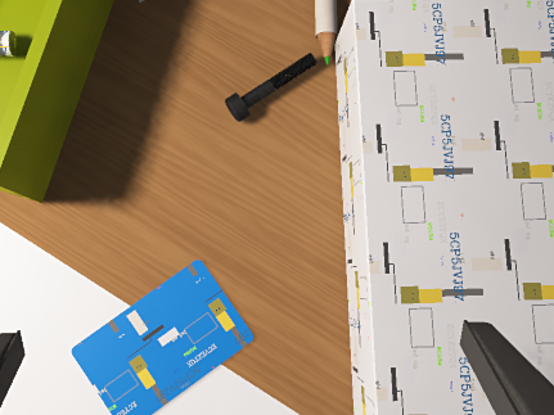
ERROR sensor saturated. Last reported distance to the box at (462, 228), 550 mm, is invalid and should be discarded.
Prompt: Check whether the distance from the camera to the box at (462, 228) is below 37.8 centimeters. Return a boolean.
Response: true

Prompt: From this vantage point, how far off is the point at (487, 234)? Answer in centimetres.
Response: Roughly 28.7 centimeters from the viewpoint.

